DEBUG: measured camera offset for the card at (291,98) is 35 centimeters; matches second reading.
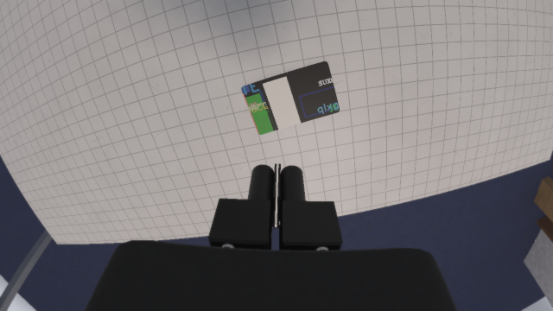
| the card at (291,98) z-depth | 35 centimeters |
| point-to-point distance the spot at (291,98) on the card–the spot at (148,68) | 19.6 centimeters |
